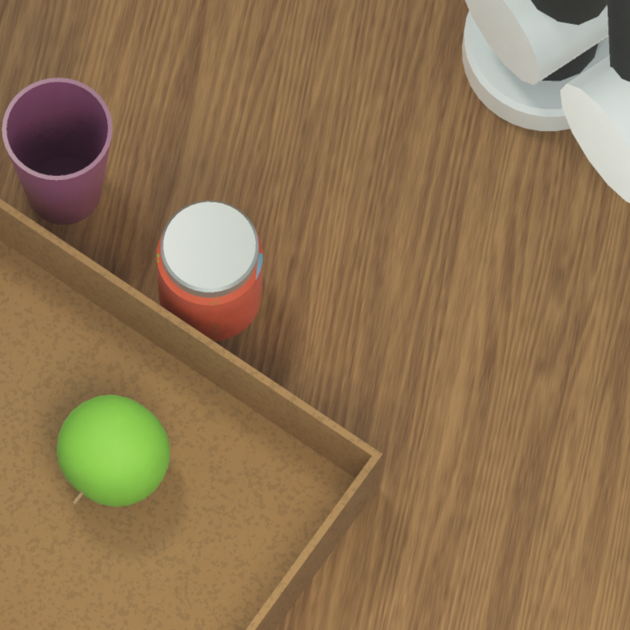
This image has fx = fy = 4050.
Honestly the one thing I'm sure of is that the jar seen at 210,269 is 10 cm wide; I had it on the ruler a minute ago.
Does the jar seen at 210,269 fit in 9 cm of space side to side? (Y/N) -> N.
